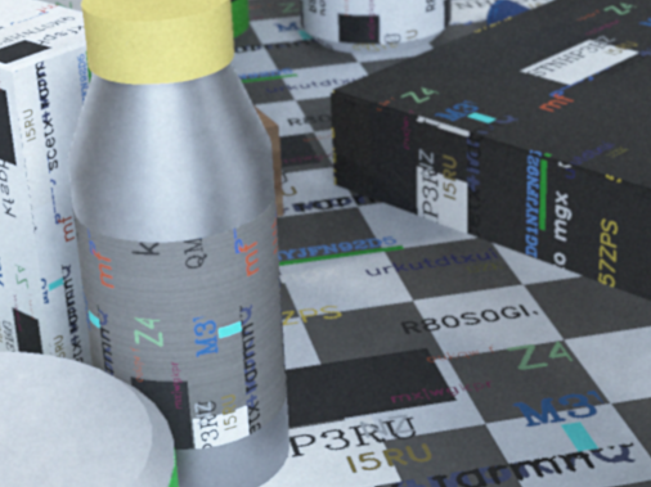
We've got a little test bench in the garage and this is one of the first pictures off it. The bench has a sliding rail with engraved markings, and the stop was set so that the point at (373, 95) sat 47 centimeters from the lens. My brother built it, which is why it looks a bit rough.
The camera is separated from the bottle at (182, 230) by 31 centimeters.
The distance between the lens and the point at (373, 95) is 47 centimeters.
